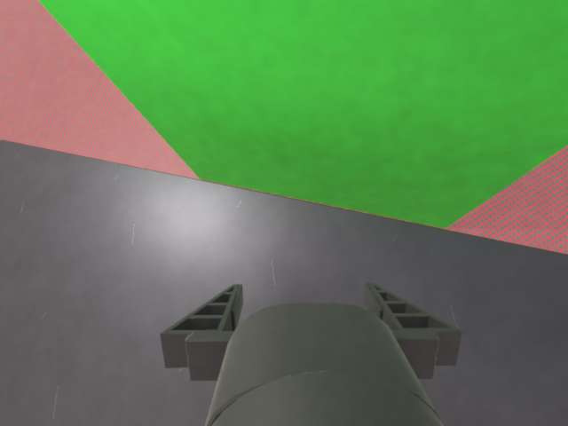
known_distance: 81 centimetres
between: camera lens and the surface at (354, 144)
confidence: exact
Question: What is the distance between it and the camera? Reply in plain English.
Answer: That's 81 centimetres.

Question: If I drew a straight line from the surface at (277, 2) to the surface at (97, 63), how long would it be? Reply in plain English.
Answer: Straight line: 61.5 centimetres.

